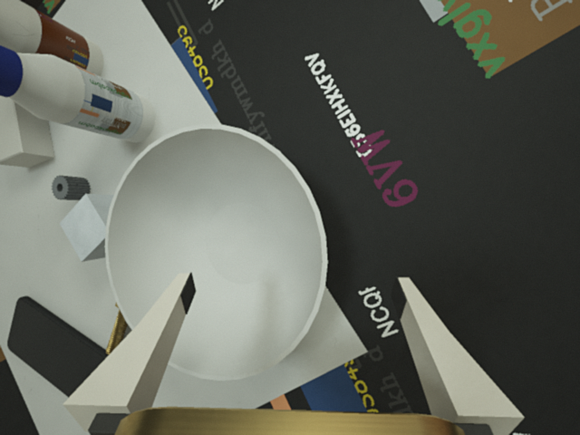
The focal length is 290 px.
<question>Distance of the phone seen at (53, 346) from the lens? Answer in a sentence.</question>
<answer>Measured from the camera, the phone seen at (53, 346) is 325mm away.</answer>
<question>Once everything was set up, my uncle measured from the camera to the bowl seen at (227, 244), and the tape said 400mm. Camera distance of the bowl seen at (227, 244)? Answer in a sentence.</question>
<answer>The bowl seen at (227, 244) has a depth from the camera of 400mm.</answer>
